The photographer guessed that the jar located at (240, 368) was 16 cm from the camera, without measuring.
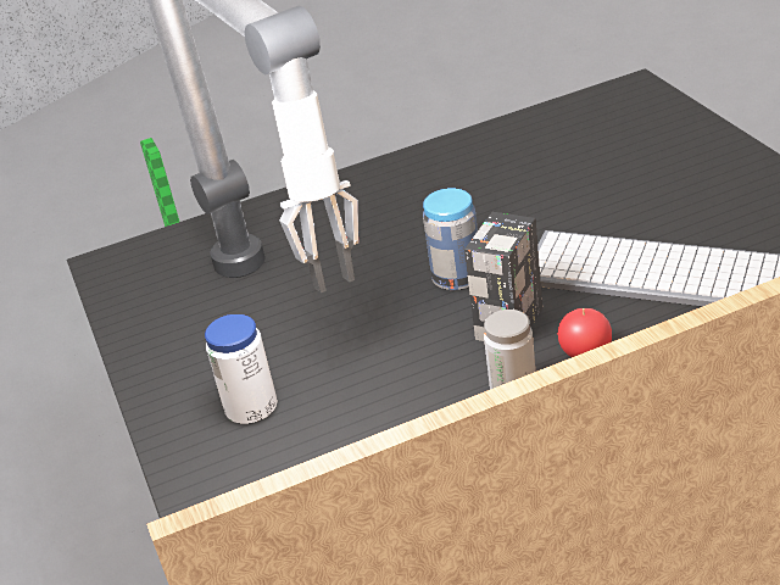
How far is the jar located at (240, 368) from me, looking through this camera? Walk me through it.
Physical size ≈ 14.8 cm
Endpoints: (225, 315), (256, 421)
Size in pixels = √((256 - 225)² + (421 - 315)²) = 110 px
Focal length ≈ 1190 px
Depth = focal length × physical size / size in pixels = 1190 × 14.8 / 110 = 160.1 cm
